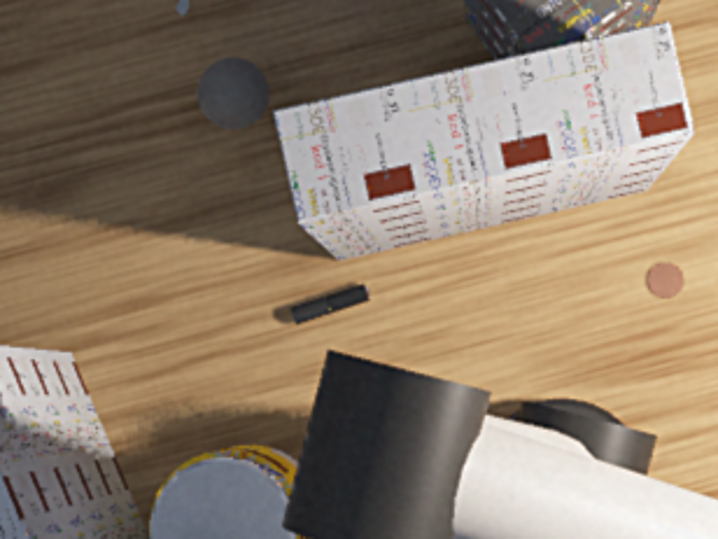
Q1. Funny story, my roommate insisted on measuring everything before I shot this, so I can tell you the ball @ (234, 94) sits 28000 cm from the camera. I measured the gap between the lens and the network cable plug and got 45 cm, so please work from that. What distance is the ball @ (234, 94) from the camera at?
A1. About 124.5 cm, going by the photo. Is 28000 cm a typo?

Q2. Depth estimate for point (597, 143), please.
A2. 98.3 cm

